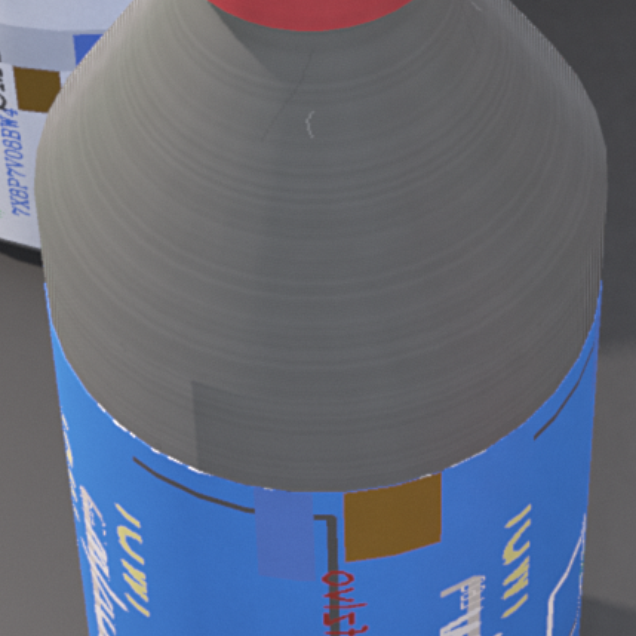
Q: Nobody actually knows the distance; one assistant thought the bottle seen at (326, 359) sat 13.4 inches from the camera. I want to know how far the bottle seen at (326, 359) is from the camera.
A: 15.8 inches
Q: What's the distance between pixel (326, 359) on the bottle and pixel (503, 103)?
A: 1.3 inches
